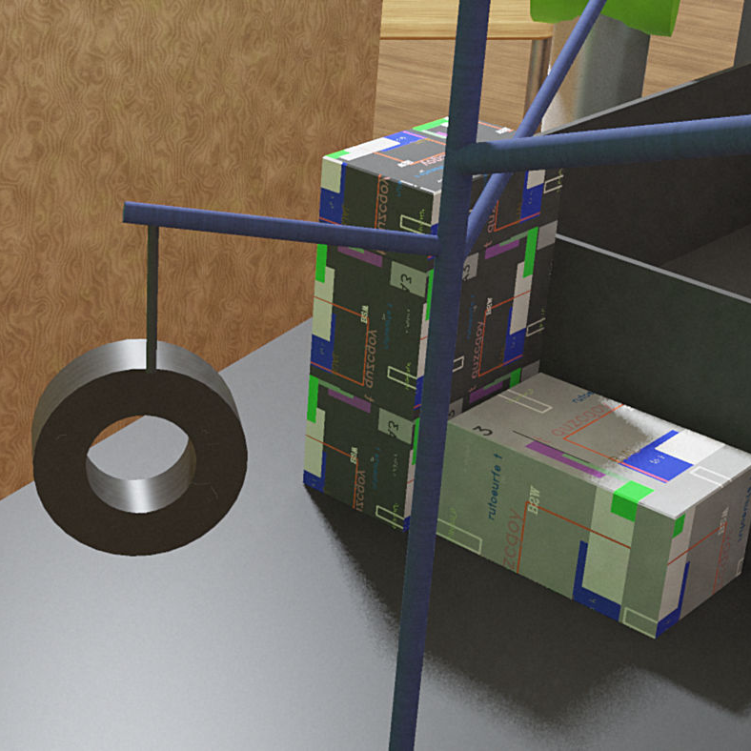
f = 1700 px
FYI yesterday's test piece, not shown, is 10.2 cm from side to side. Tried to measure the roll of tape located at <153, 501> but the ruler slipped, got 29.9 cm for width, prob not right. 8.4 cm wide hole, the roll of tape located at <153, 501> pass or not Yes
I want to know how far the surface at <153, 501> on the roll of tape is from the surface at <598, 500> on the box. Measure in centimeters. 26.9 cm
